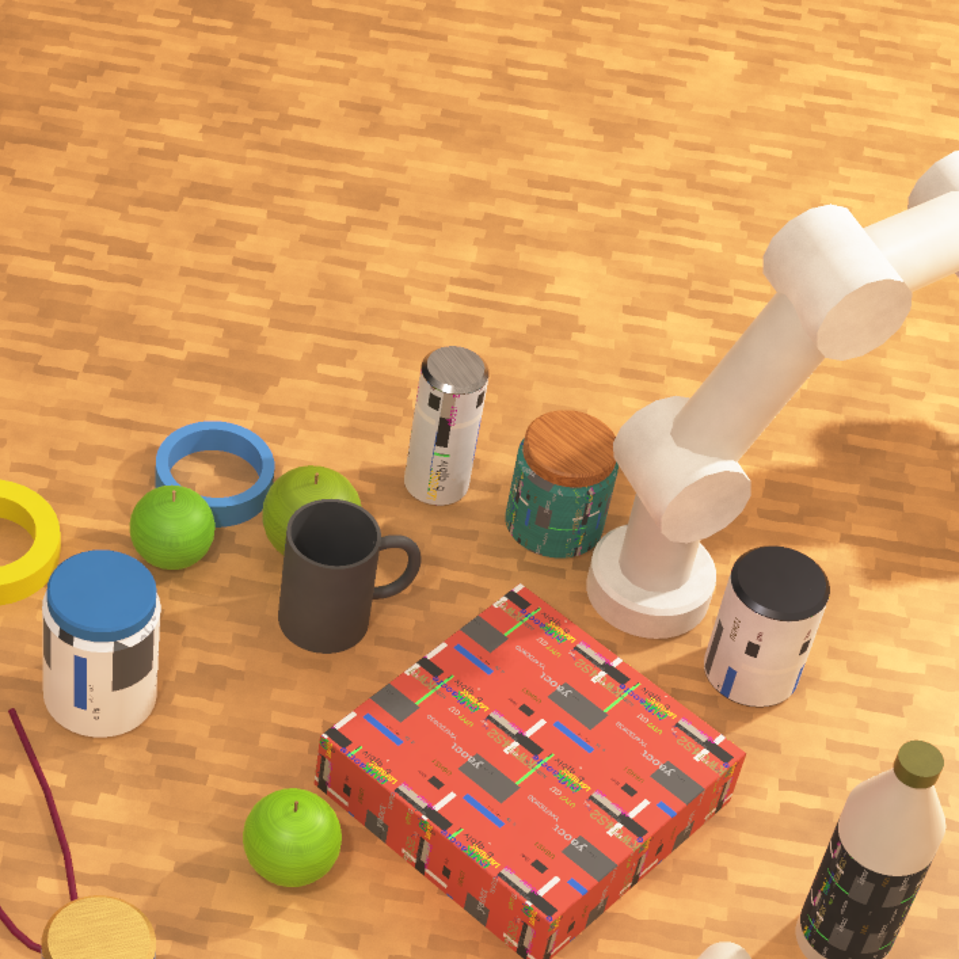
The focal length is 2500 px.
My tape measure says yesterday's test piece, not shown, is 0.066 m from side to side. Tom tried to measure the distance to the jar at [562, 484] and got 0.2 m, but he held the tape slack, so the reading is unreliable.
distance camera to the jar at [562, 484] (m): 1.9
